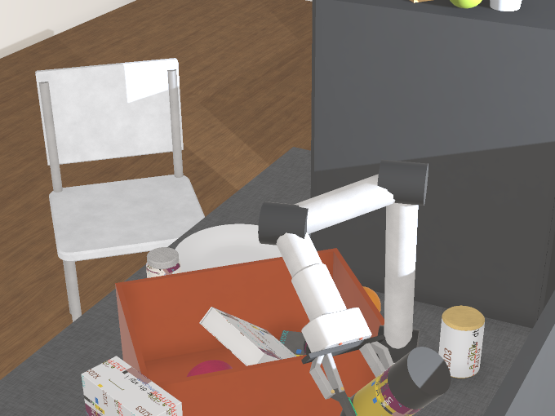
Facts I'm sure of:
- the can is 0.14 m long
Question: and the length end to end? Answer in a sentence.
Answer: The true length of the can, not its pixel size, is 0.14 m.

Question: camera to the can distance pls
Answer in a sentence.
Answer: Seen from the camera, the can lies at a depth of 1.935 m.

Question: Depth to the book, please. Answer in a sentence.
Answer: The depth of the book is 1.782 m.

